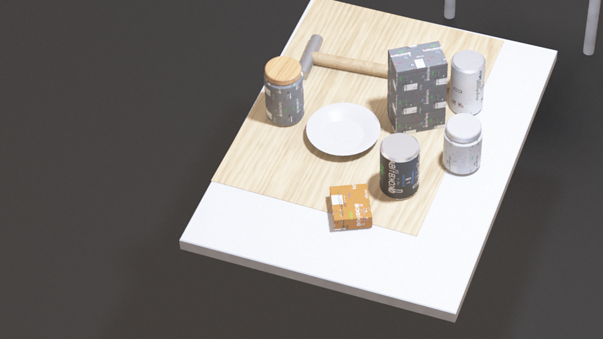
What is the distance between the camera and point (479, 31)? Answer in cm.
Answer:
440 cm
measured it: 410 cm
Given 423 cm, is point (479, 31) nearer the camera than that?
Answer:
Yes
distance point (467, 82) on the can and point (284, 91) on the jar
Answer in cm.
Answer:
33 cm
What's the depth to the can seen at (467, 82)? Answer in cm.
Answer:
300 cm
